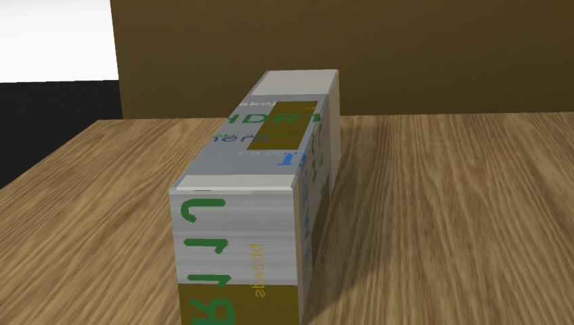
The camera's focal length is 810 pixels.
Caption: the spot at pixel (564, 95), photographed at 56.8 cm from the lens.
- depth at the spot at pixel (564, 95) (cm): 56.8
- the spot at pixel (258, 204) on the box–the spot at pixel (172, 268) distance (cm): 7.4
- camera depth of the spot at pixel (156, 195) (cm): 38
